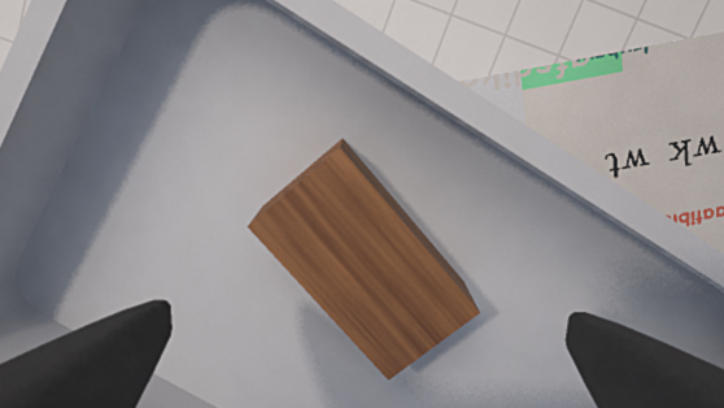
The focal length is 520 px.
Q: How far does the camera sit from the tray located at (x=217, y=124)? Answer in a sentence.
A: The tray located at (x=217, y=124) has a depth from the camera of 18.4 cm.
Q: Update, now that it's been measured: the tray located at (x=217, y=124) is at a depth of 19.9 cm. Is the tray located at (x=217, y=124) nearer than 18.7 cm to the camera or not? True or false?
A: False
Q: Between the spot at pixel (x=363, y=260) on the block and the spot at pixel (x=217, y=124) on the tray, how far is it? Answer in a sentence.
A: From the spot at pixel (x=217, y=124) on the tray to the spot at pixel (x=363, y=260) on the block it is 7.8 cm.
